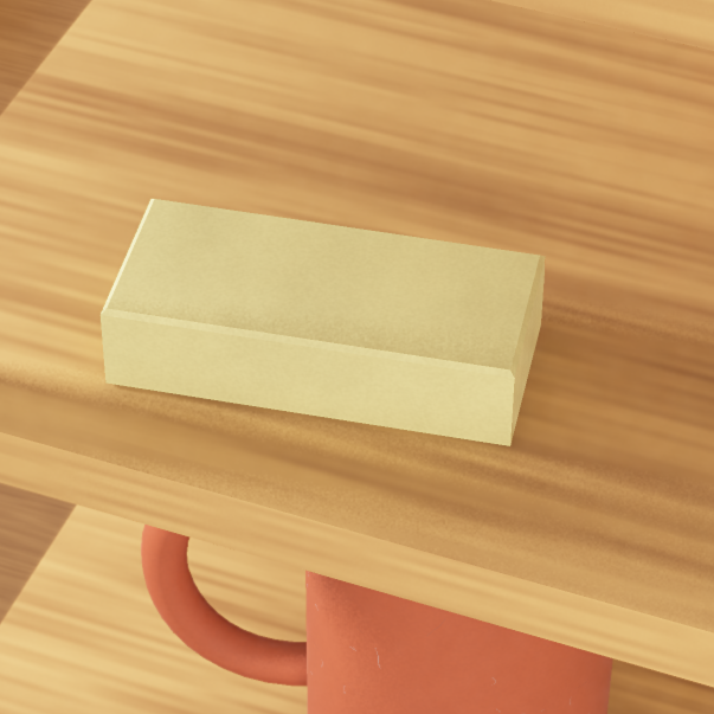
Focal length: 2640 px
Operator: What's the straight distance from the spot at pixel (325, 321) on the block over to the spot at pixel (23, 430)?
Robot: 5.8 centimeters
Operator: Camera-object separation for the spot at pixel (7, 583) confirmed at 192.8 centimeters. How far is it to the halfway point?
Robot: 96.4 centimeters
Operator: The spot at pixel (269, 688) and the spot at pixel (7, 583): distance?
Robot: 134.6 centimeters
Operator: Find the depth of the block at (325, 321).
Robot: 47.3 centimeters
